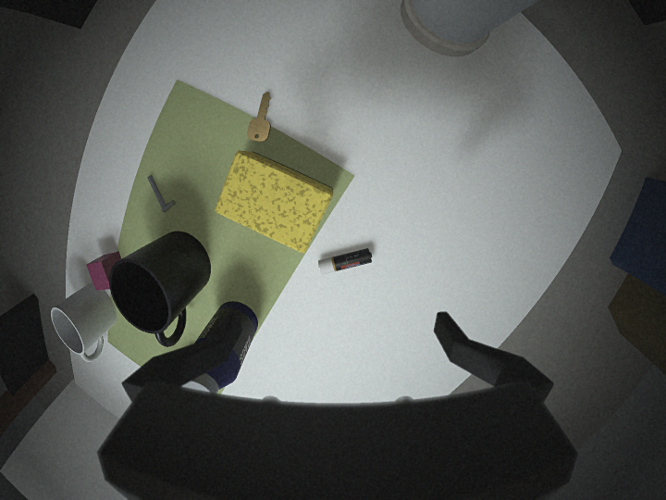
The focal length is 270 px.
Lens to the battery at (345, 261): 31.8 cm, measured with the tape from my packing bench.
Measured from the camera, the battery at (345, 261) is 31.8 cm away.
